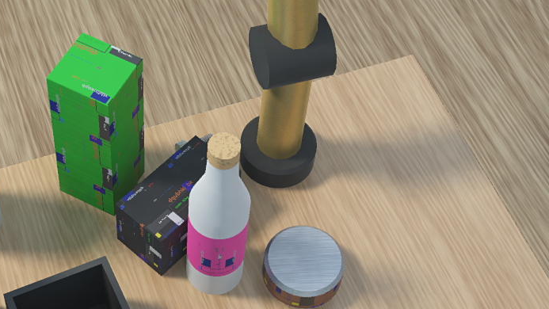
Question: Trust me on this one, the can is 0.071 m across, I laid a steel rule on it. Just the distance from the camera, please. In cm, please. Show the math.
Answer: True span ~ 7.1 cm (your figure)
Endpoints: (264, 259), (342, 274)
Apparent span = sqrt((342 - 264)**2 + (274 - 259)**2) = 79 px
Focal length ~ 1160 px
Depth = focal length * true span / apparent span = 1160 * 7.1 / 79 = 104.3 cm
